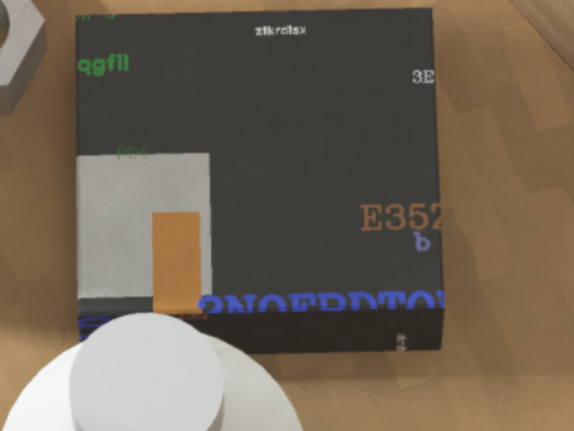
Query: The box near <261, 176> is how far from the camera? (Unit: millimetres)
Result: Estimated at 1069 mm.
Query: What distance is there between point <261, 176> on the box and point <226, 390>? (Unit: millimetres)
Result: Around 144 mm, point to point.
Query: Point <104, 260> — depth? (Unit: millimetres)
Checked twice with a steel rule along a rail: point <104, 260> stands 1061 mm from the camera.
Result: That's 1061 mm.
